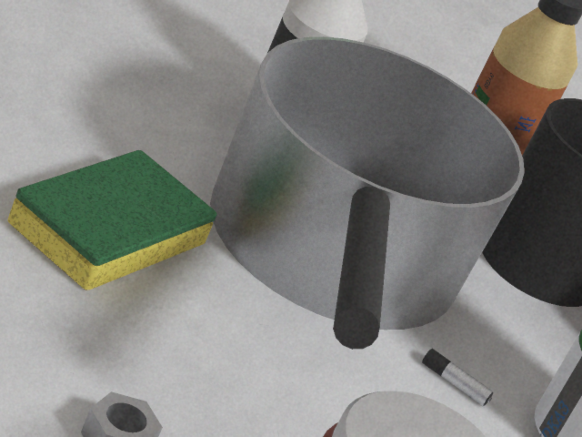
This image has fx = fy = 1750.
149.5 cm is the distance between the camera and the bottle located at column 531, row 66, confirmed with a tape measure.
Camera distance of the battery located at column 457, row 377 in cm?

128.3 centimeters

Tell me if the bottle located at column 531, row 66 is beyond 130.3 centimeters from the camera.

yep

